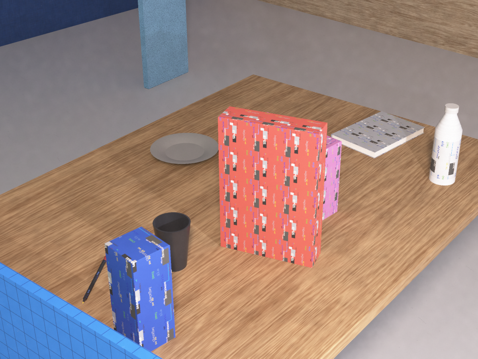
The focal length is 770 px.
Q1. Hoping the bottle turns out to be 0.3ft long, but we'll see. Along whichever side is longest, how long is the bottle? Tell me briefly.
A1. Along its longest axis, the bottle measures 0.6ft.

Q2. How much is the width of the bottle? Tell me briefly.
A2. The width of the bottle is 0.2ft.

